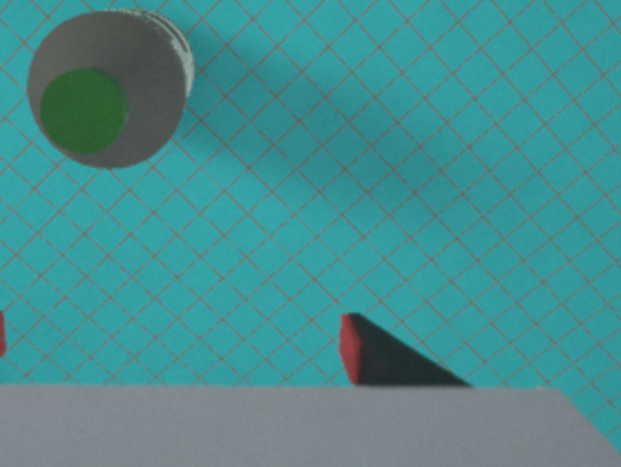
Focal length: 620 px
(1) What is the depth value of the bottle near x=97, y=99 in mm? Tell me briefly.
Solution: Maybe 207 mm.
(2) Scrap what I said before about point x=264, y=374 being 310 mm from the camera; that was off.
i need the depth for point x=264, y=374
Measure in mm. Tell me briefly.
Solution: 449 mm, roughly.
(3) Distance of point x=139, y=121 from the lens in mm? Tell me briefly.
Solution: Close to 238 mm.
